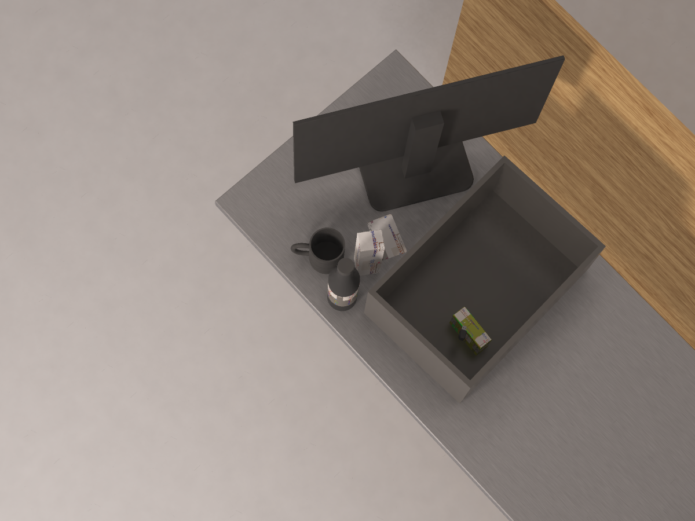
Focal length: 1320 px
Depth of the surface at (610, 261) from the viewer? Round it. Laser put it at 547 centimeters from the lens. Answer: 547 centimeters
